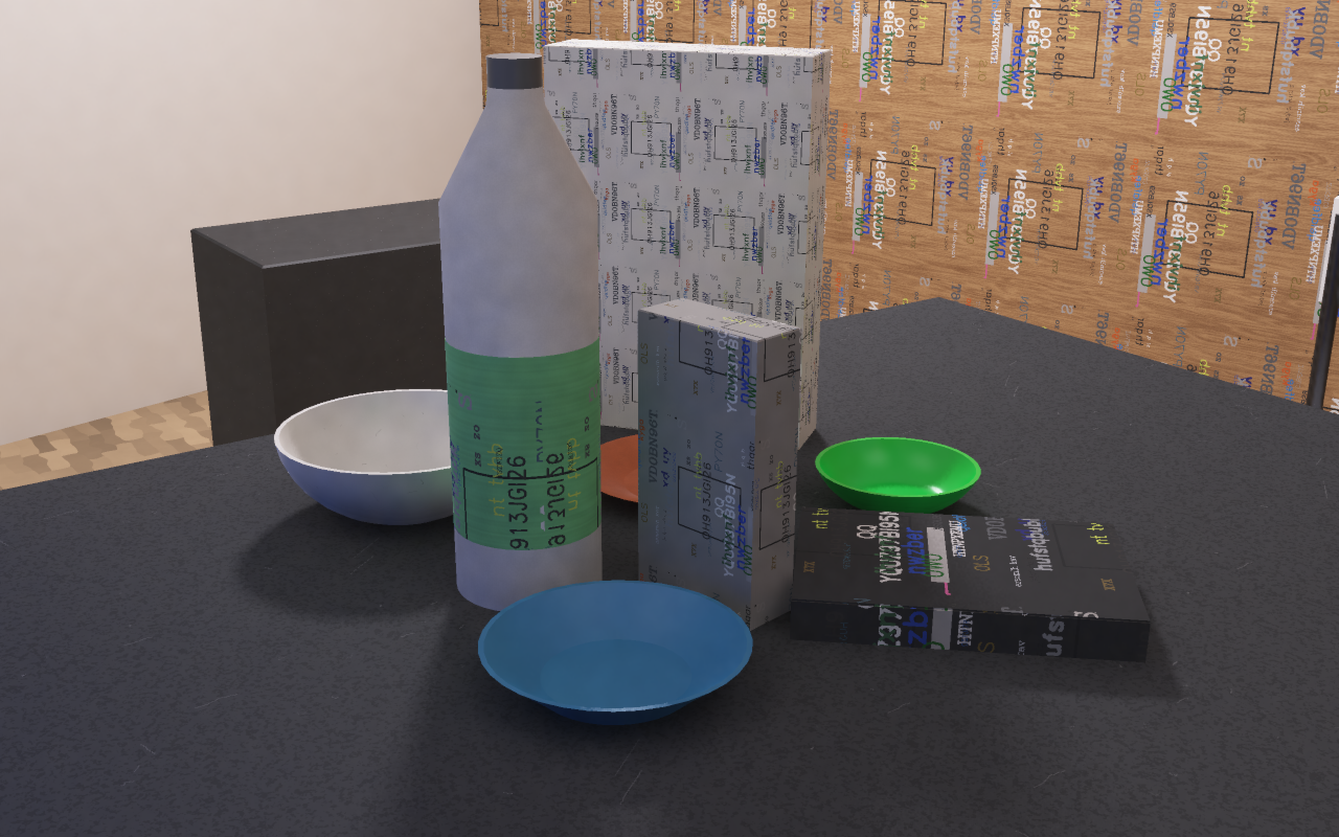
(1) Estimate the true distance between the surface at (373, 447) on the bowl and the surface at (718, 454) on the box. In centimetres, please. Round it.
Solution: Approximately 33 centimeters.
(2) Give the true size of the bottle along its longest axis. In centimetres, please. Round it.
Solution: Approximately 30 centimeters.
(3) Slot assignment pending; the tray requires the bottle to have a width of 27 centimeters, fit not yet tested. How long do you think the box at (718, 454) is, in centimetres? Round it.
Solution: Approximately 17 centimeters.
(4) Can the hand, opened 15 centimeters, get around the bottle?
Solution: Yes.
